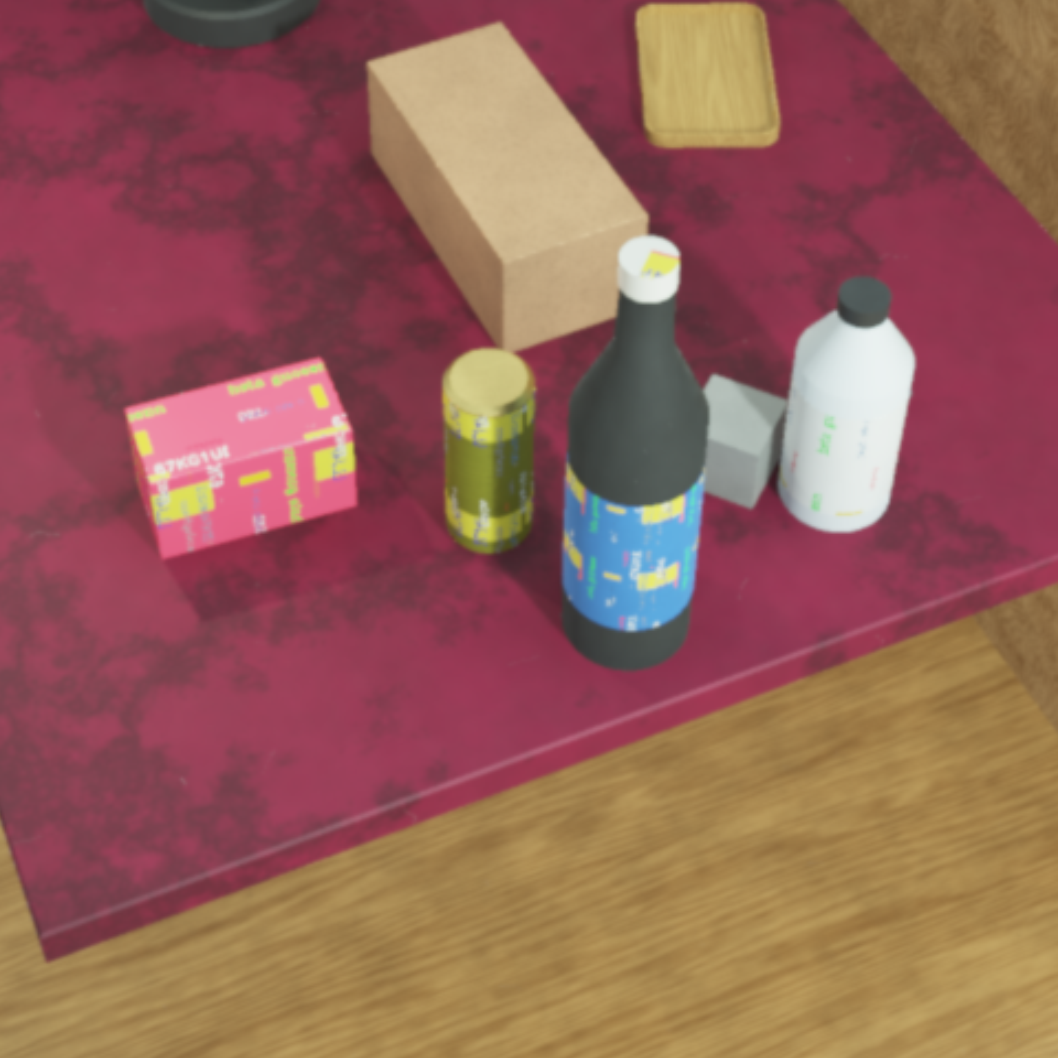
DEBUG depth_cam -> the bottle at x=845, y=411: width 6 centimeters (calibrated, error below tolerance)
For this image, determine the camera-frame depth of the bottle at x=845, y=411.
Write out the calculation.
Actual size = 6.0 cm (as stated)
Opposite edges: (791, 394), (904, 412)
Apparent size = √((904 − 791)² + (412 − 394)²) = 114 px
Focal length ≈ 2270 px
Distance = focal length × actual size ÷ apparent size = 2270 × 6.0 ÷ 114 = 119.5 cm
